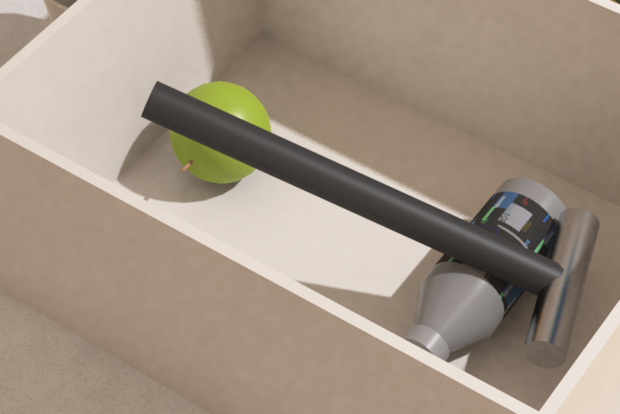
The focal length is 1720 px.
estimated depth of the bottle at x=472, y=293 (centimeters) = 106.9
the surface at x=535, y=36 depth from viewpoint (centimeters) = 112.3
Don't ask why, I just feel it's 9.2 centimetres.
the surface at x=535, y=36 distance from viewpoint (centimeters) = 112.3
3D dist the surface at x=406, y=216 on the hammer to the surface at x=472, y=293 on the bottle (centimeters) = 6.4
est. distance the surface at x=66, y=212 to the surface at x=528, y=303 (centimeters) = 31.3
